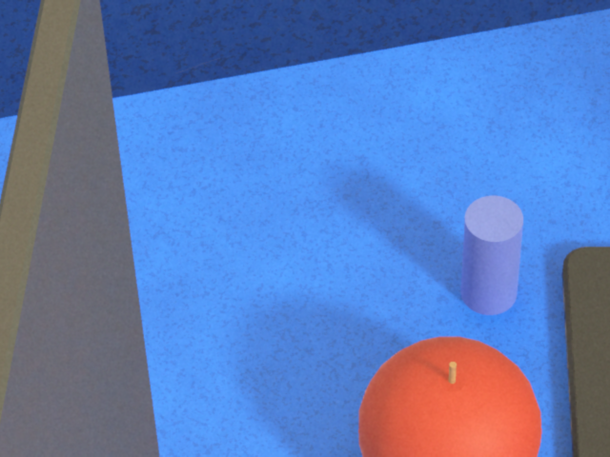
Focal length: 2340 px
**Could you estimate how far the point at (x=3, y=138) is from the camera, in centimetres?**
The camera is 97.4 centimetres from the point at (x=3, y=138).

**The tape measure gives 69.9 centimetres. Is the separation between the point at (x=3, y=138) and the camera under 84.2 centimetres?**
yes

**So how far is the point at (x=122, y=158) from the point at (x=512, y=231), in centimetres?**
12.8 centimetres

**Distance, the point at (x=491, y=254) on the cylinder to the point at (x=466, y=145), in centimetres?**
Straight line: 6.8 centimetres.

